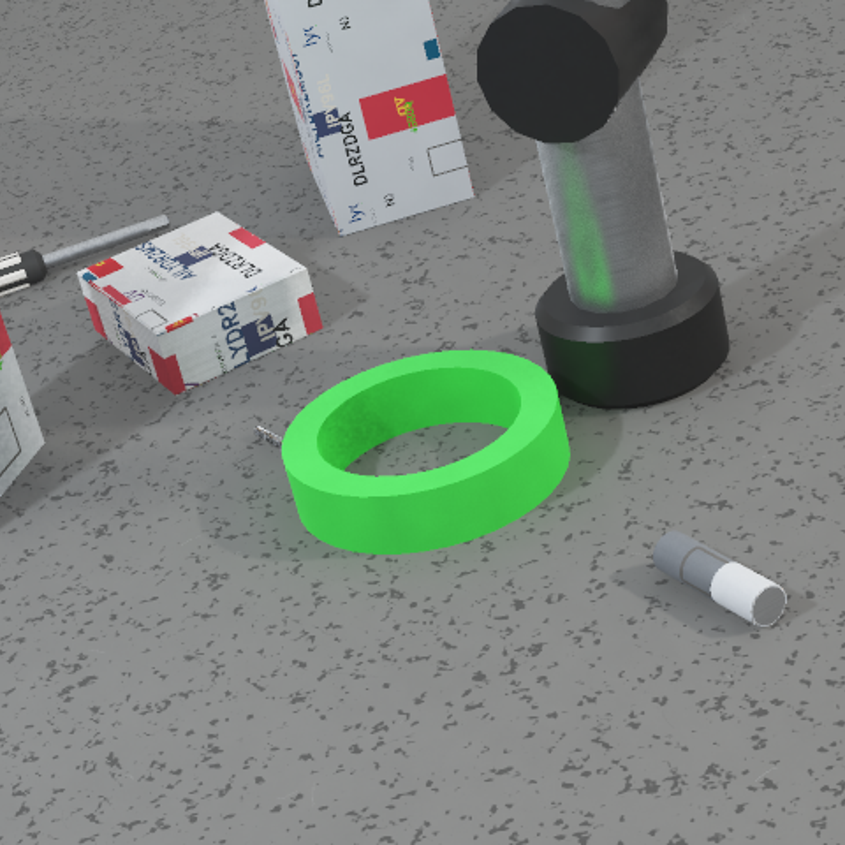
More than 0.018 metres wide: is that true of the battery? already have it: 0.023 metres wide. yes
